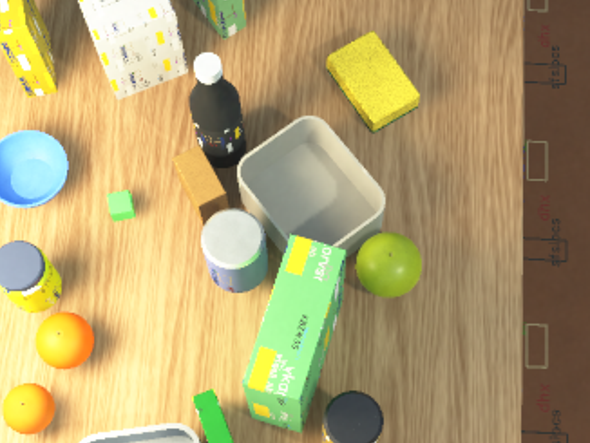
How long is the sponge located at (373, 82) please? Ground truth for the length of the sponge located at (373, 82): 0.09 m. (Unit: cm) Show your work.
Physical span = 9.0 cm (given)
So the length is 9.0 cm.
